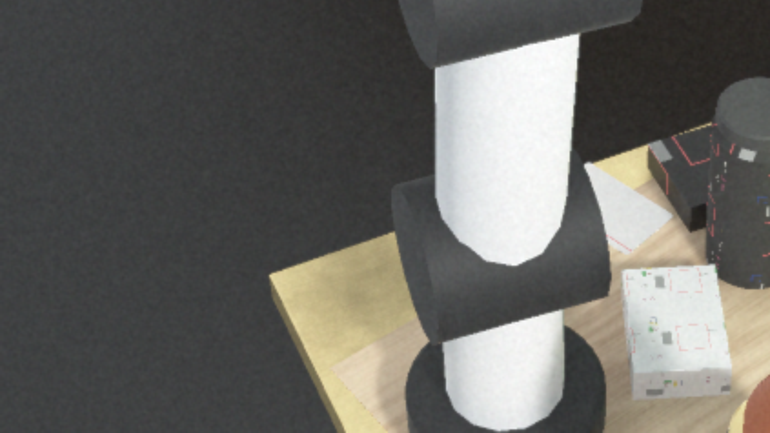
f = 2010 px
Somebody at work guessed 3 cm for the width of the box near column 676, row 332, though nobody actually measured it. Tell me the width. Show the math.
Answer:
Depth ≈ 137.4 cm
Opposite edges: (627, 337), (723, 326)
Size in the image = √((723 - 627)² + (337 - 326)²) = 97 px
Physical size = depth × size in the image / focal length = 137.4 × 97 / 2010 = 6.6 cm
